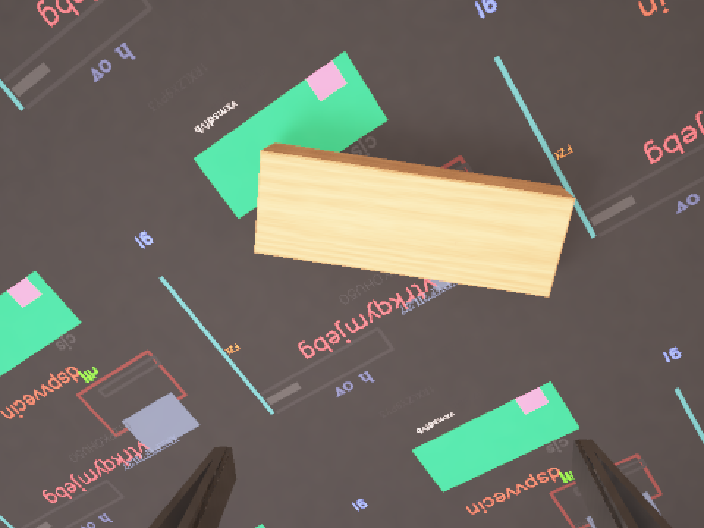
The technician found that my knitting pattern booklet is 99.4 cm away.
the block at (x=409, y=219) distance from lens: 21.2 cm
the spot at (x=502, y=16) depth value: 20.6 cm
